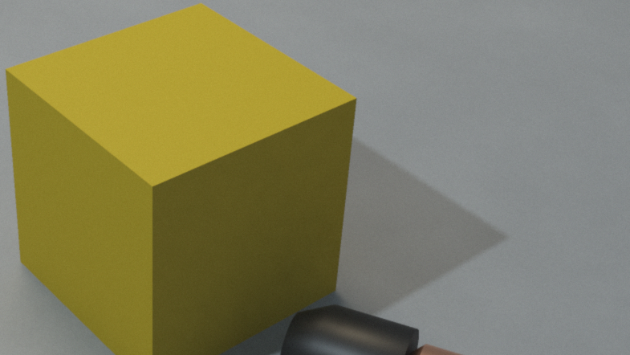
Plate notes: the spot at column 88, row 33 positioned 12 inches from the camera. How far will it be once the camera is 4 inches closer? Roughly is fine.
8 inches.
